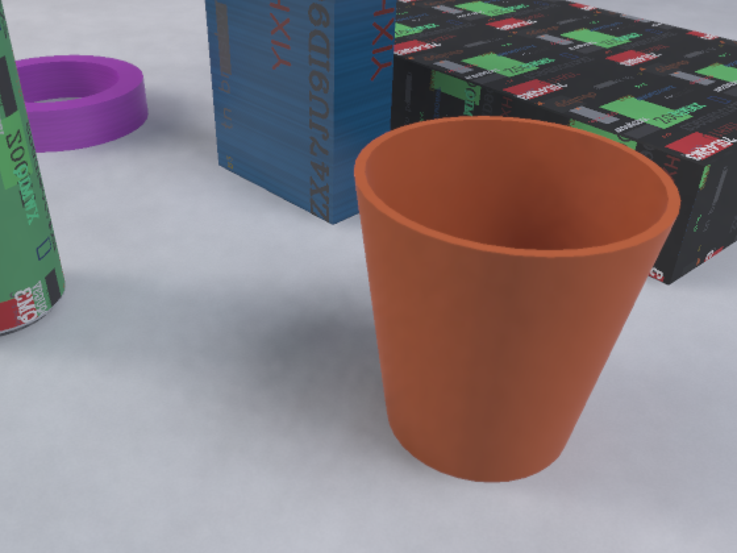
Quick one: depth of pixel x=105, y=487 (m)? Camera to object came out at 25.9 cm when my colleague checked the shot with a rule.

0.259 meters

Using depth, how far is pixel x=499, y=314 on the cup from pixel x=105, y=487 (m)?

0.15 meters

